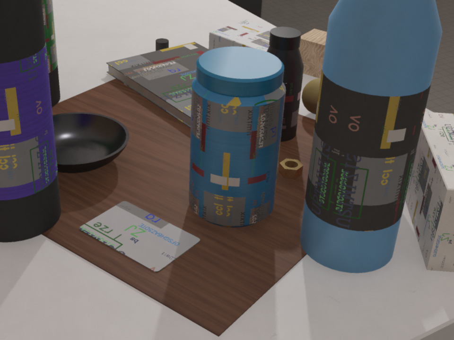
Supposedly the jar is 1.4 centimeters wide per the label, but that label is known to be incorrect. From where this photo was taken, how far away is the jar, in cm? Approximately 52.1 centimeters.
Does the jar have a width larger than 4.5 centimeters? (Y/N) Y
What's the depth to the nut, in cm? The camera is 64 centimeters from the nut.
